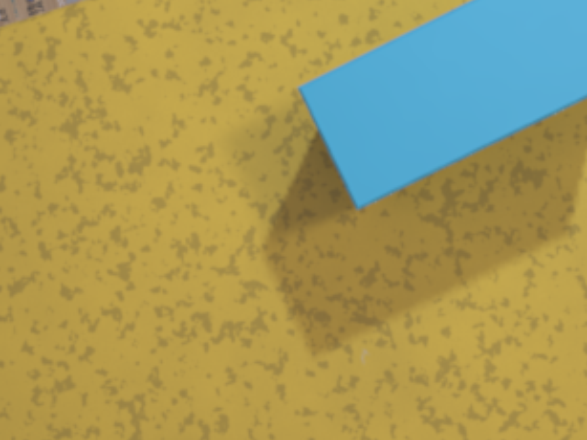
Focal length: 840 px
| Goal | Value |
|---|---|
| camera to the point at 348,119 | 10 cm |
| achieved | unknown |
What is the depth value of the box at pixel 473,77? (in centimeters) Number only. 22.4
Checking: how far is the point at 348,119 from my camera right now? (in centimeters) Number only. 23
